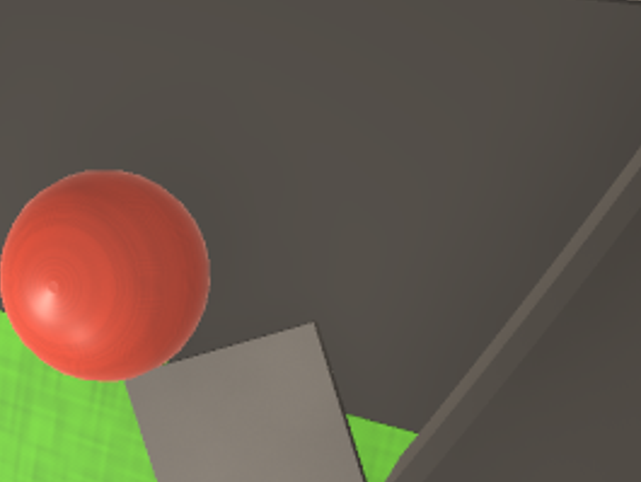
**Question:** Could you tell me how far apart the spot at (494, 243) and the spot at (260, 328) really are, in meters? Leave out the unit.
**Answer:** 0.071

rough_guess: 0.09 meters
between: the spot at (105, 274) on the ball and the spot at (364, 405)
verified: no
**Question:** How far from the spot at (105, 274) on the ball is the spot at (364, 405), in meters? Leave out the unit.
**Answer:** 0.086

